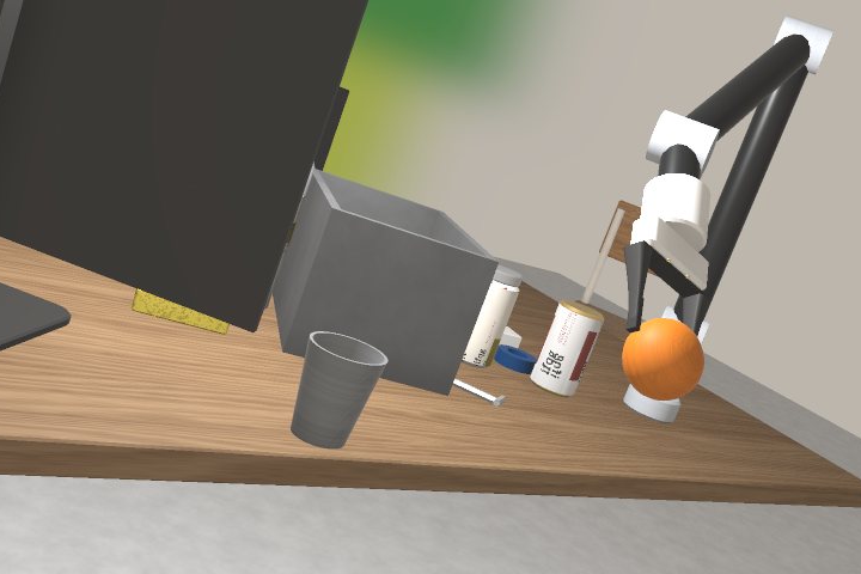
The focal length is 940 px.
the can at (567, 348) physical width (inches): 2.6
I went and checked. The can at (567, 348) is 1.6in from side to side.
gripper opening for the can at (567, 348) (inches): 1.6
